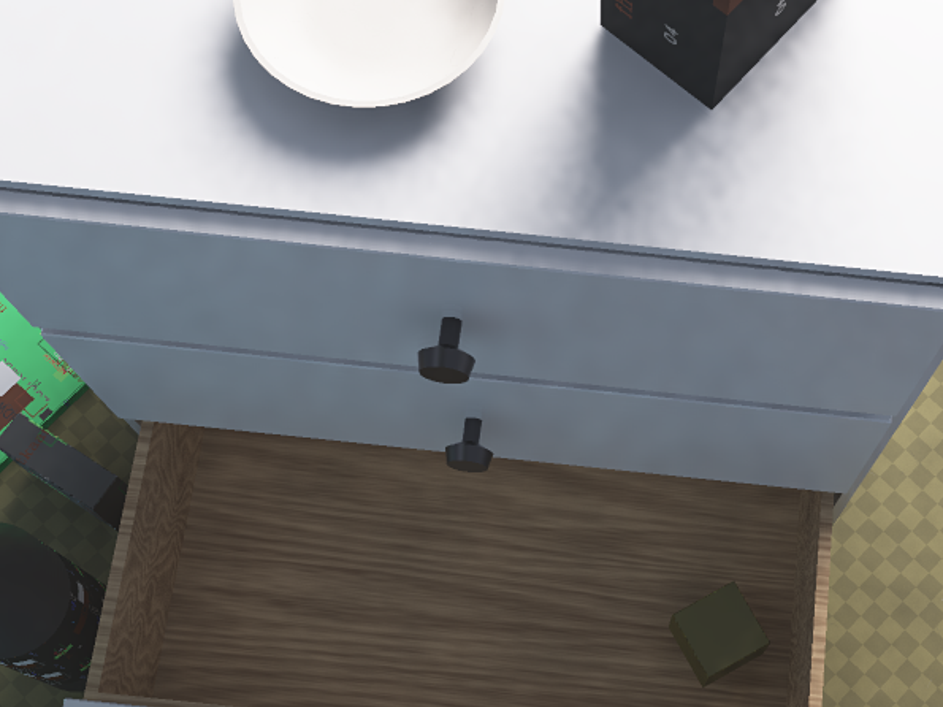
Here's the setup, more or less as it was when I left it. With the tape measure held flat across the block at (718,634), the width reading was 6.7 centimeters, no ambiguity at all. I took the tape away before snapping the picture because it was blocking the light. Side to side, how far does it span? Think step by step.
Physical size = 6.7 cm (as stated)
Answer: 6.7 cm
